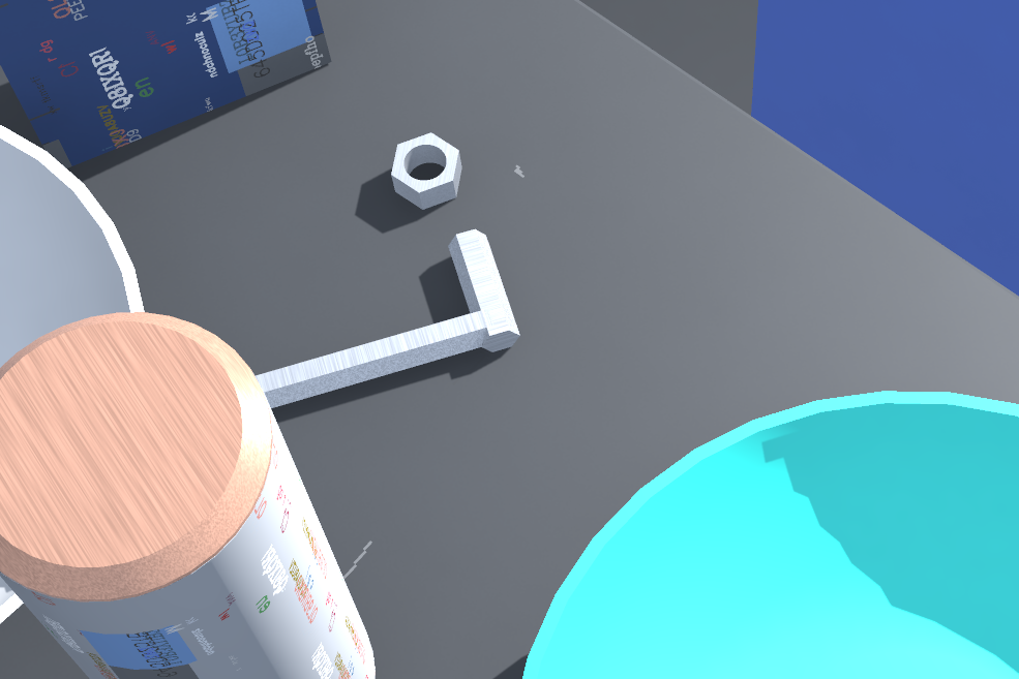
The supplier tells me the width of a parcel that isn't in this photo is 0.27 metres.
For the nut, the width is 0.018 metres.
